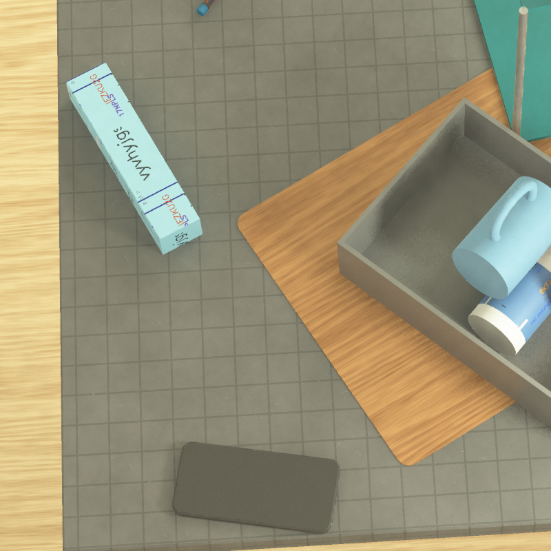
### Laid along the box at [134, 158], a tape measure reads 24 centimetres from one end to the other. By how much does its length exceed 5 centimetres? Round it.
19 centimetres

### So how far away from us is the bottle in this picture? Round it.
310 centimetres

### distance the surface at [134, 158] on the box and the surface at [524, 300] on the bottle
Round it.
49 centimetres

